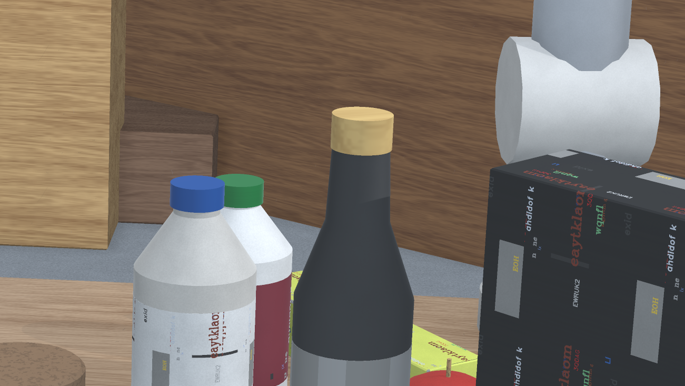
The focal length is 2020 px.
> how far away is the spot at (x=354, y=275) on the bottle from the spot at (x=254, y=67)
3484 mm
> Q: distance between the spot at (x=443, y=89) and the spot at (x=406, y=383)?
3183 mm
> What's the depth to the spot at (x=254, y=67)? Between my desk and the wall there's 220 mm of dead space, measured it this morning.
4437 mm
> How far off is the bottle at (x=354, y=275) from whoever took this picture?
973 mm
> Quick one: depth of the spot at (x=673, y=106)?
3872 mm
